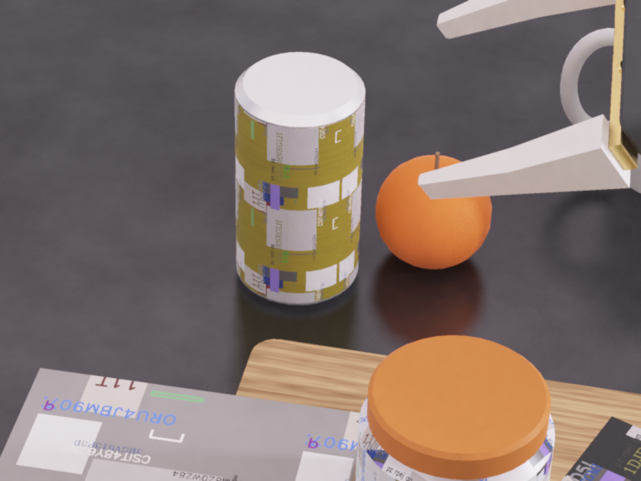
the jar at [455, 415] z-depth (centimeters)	80.1
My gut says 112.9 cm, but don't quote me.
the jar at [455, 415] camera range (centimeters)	80.1
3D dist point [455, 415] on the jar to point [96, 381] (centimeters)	21.4
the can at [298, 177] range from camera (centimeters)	96.4
